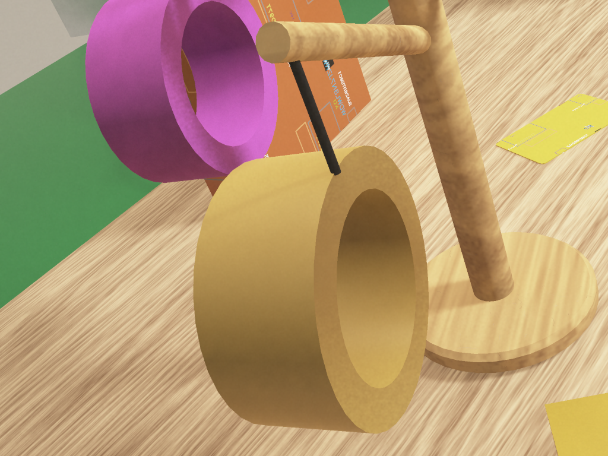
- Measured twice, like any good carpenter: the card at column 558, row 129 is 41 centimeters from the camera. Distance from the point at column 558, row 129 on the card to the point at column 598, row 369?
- 17.8 centimeters
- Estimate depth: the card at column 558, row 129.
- 41 centimeters
